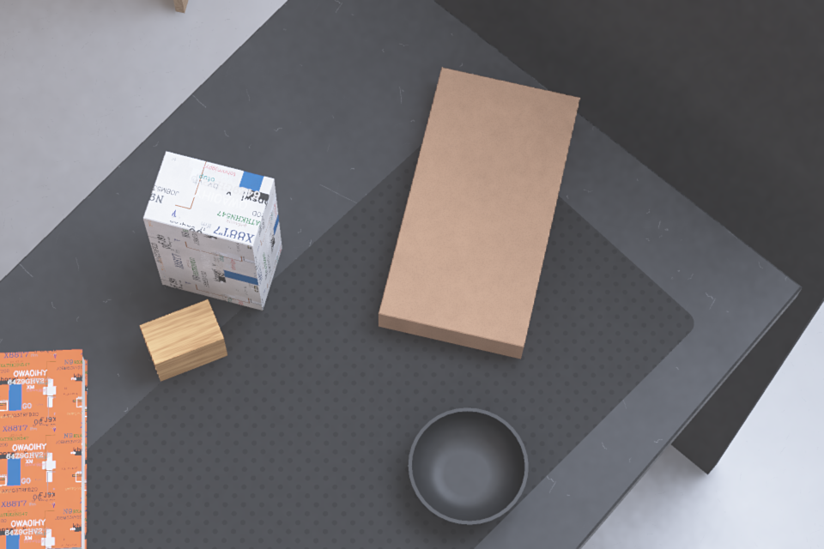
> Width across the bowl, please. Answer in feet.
0.3 feet
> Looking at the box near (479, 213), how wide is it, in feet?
0.4 feet
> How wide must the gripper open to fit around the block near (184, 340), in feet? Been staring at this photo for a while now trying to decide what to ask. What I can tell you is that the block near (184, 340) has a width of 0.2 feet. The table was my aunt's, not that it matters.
0.2 feet
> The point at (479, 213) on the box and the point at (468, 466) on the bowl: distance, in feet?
0.7 feet
